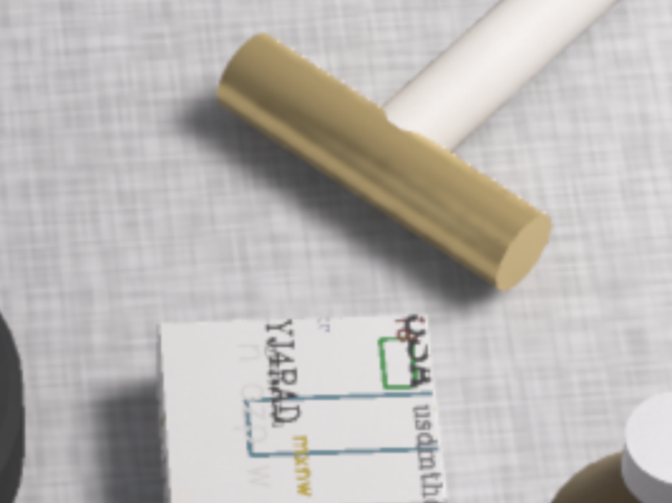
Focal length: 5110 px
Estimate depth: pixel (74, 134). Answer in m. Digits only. 1.57
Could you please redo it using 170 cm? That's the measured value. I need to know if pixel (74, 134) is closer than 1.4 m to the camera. nope
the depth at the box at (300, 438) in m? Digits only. 1.59
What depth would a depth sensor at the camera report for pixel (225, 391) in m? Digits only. 1.6
